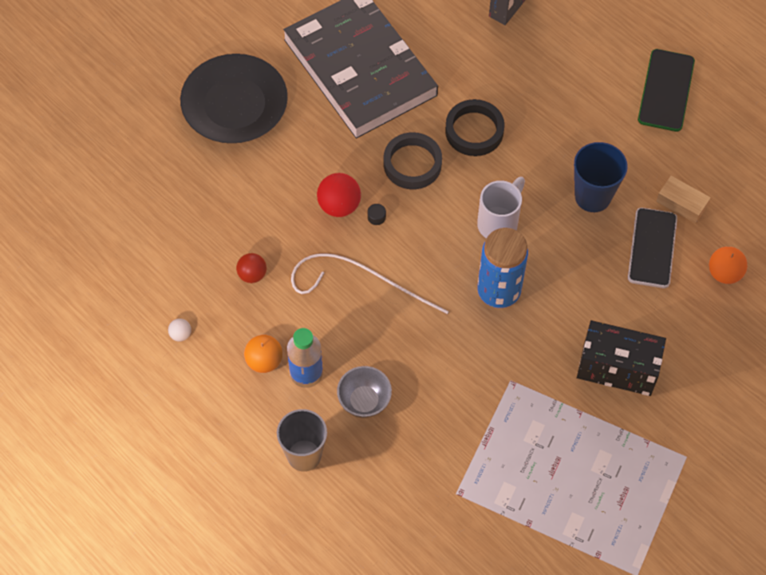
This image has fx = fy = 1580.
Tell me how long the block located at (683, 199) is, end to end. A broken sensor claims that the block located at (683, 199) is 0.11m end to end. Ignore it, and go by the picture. about 0.08m
